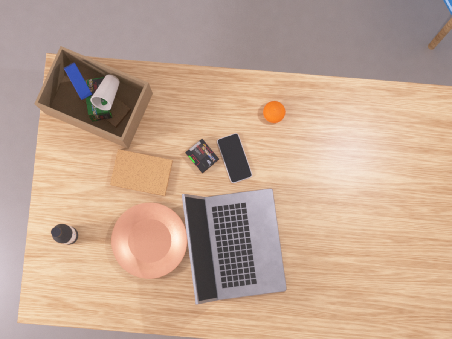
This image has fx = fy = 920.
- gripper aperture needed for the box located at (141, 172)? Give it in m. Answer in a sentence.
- In reality, the box located at (141, 172) is 0.12 meters wide.
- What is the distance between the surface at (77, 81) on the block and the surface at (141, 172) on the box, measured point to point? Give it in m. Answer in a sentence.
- The surface at (77, 81) on the block and the surface at (141, 172) on the box are 0.36 meters apart.
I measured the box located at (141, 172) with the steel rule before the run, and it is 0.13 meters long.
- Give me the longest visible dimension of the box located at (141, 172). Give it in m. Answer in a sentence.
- The longest visible dimension of the box located at (141, 172) is 0.13 meters.
